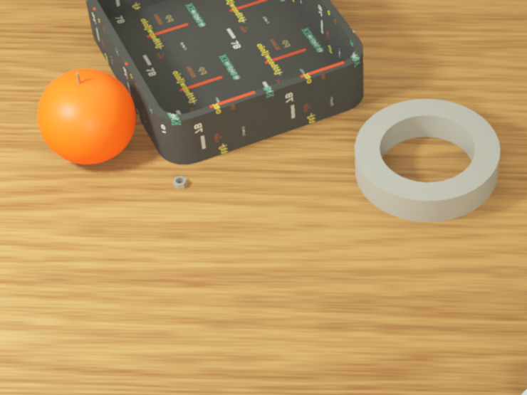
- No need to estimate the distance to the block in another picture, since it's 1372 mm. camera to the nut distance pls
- The distance between the lens and the nut is 1102 mm.
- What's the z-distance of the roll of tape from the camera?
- Relative to the camera, the roll of tape sits at a depth of 1059 mm.
